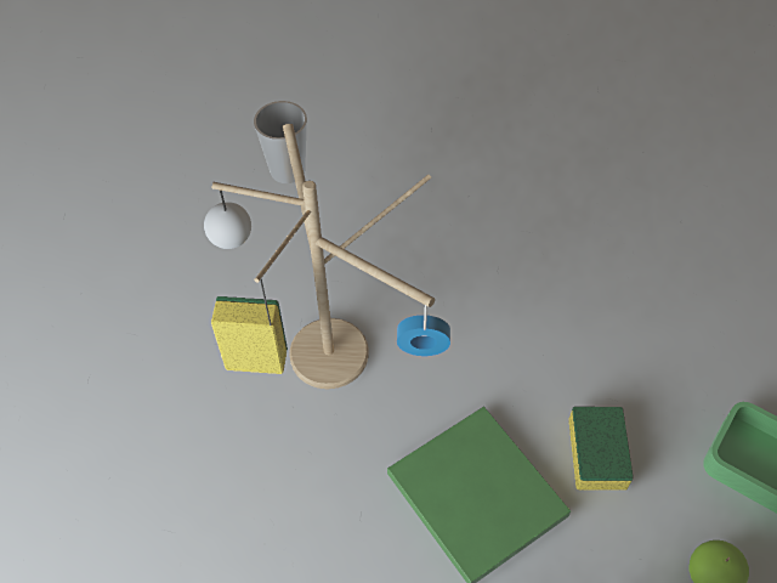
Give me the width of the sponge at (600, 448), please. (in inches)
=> 3 inches
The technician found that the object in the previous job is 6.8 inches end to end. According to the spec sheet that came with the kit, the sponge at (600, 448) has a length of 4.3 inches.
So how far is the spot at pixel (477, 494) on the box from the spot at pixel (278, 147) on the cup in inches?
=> 20.6 inches
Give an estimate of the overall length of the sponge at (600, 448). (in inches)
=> 4.3 inches
